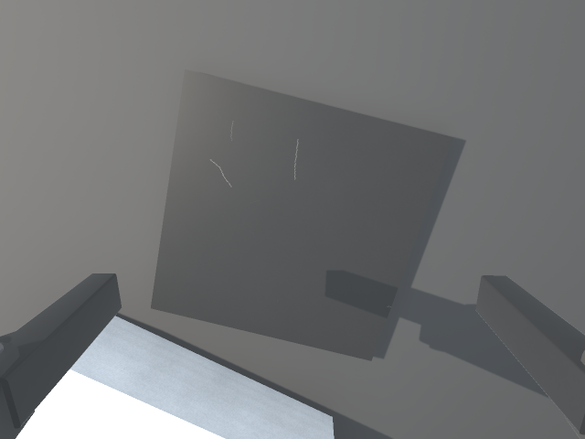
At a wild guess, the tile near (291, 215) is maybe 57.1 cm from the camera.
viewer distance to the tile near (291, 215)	15.4 cm
